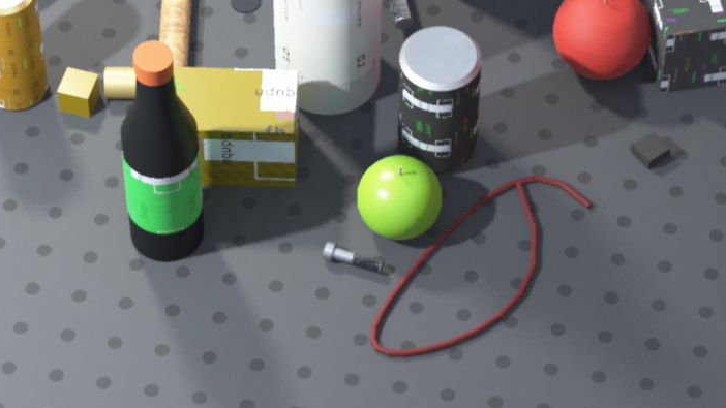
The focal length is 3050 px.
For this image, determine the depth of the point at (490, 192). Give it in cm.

251 centimeters

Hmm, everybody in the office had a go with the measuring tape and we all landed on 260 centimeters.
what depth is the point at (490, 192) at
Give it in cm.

260 centimeters

